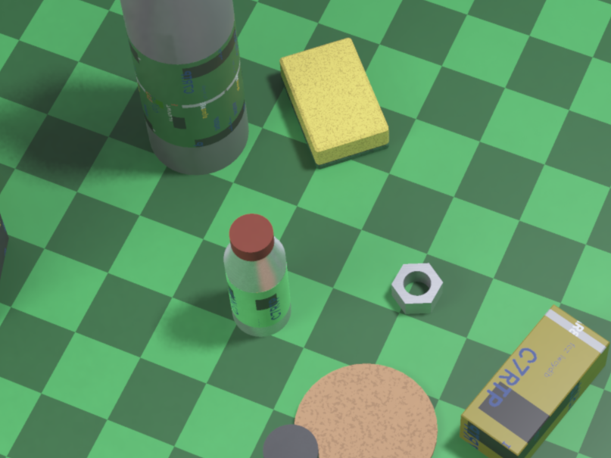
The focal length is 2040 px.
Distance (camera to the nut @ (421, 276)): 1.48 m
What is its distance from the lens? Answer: 1.48 m
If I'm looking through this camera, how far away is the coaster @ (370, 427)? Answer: 1.43 m
